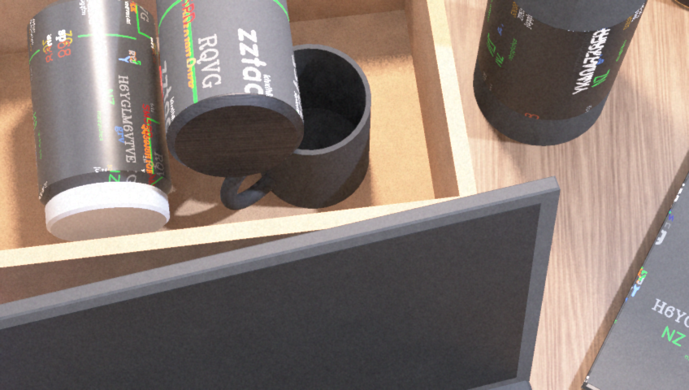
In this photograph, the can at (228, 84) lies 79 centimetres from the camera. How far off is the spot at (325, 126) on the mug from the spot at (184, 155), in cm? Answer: 18.3 centimetres
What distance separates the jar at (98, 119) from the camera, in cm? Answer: Depth: 86.4 centimetres.
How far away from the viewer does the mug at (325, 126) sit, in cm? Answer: 98.4 centimetres.
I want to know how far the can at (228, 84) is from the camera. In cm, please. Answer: According to the information above, 79 centimetres.
